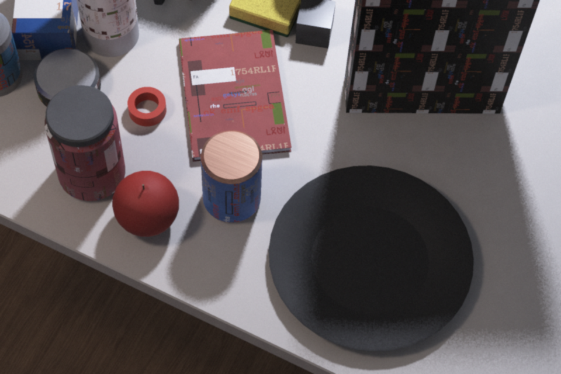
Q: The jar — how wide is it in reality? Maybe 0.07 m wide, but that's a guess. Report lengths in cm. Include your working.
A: Depth ≈ 146.3 cm
Endpoints: (51, 149), (119, 136)
Apparent size = √((119 - 51)² + (149 - 136)²) = 69 px
Focal length ≈ 1220 px
Actual size = depth · apparent size / focal length = 146.3 · 69 / 1220 = 8.3 cm
